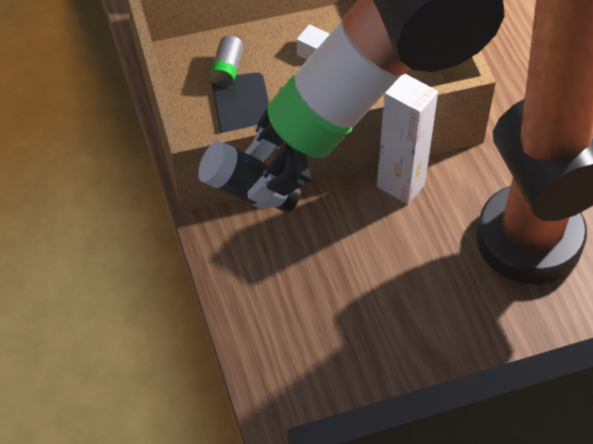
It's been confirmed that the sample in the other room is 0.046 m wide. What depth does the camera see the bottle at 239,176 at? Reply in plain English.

Close to 1.117 m.

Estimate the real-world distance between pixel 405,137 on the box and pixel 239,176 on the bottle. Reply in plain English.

It comes to 0.321 m.

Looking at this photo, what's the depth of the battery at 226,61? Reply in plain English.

The battery at 226,61 sits about 1.552 m away.

